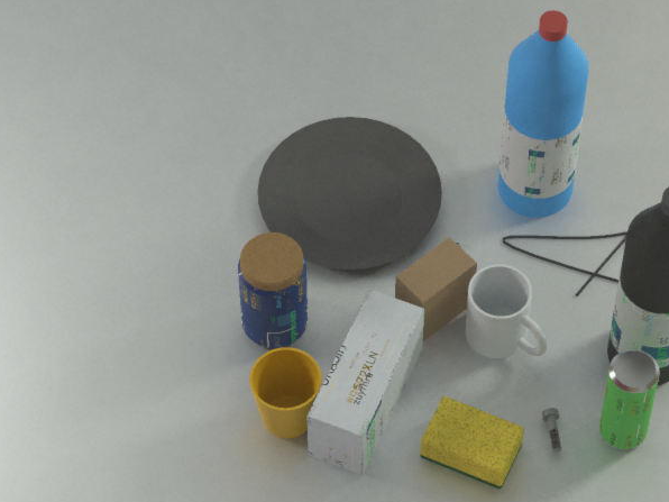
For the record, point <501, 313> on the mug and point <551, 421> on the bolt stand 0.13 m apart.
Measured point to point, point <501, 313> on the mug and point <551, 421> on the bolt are 0.13 m apart.
